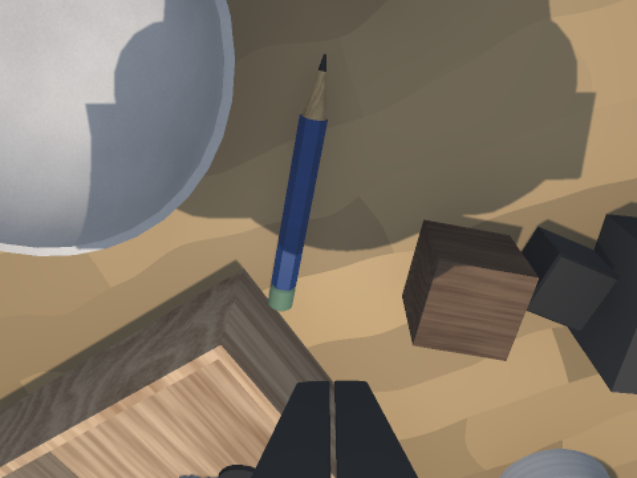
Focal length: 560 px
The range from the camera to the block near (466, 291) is 0.199 m.
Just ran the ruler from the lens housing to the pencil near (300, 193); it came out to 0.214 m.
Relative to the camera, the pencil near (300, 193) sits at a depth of 0.214 m.
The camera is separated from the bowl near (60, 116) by 0.209 m.
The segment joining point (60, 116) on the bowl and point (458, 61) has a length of 0.147 m.
